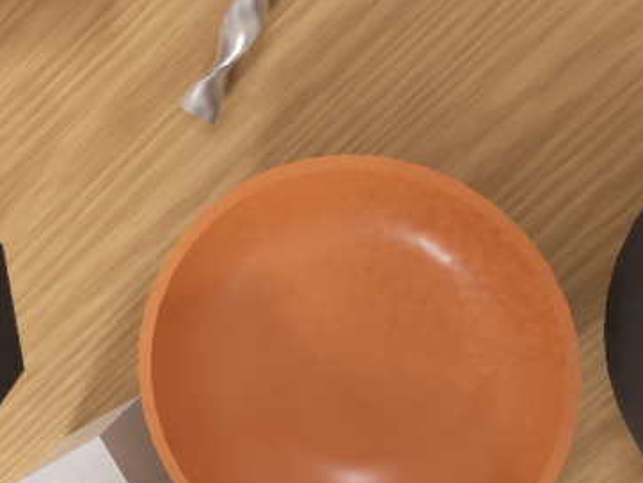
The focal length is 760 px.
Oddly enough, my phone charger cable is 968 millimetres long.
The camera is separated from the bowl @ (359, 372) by 190 millimetres.
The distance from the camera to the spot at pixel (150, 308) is 173 millimetres.
